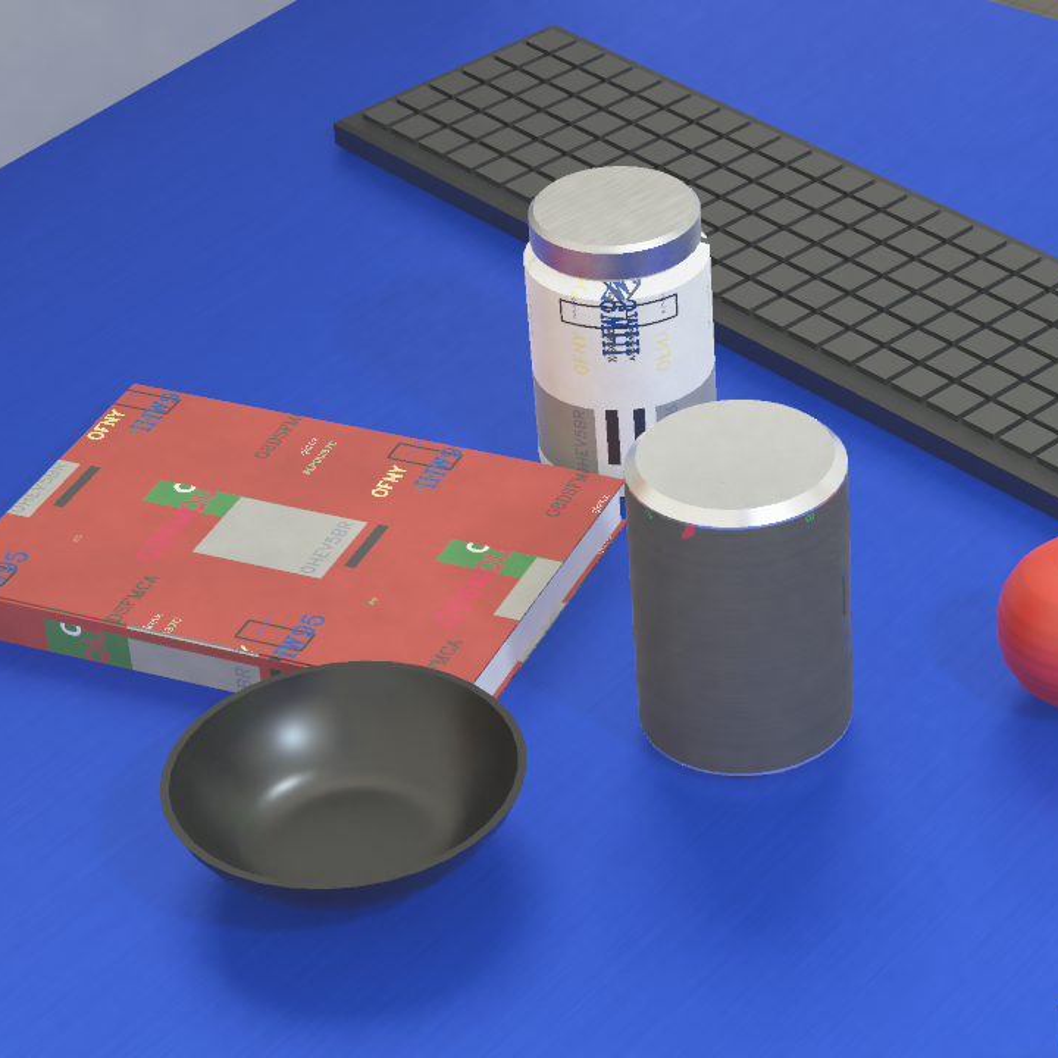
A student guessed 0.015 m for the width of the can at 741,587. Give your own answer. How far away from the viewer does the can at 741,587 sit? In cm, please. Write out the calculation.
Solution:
Real size ≈ 7.3 cm
Edges: (630, 594), (849, 583)
Apparent size = √((849 − 630)² + (594 − 583)²) = 219 px
Focal length ≈ 3590 px
Depth = focal length × real size ÷ apparent size = 3590 × 7.3 ÷ 219 = 119.7 cm
